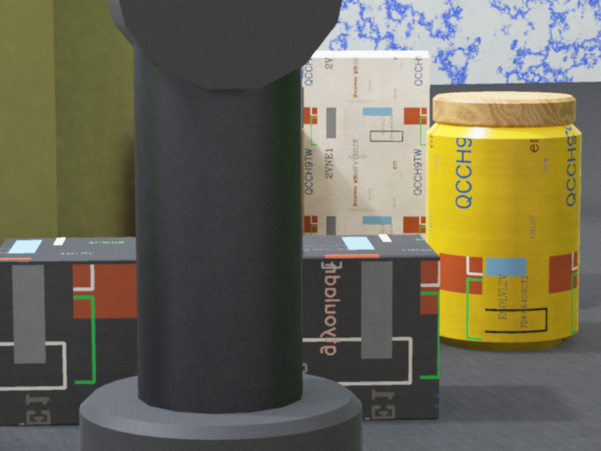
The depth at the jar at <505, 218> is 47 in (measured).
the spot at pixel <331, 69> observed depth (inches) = 54
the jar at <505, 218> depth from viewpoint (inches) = 47
